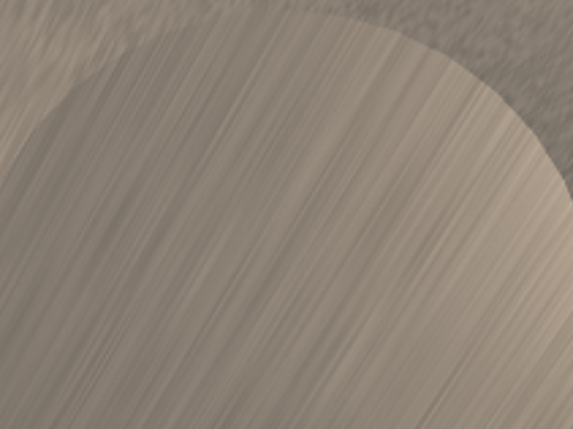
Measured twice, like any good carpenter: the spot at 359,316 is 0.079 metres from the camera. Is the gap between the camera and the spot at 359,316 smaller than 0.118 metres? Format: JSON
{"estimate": true}
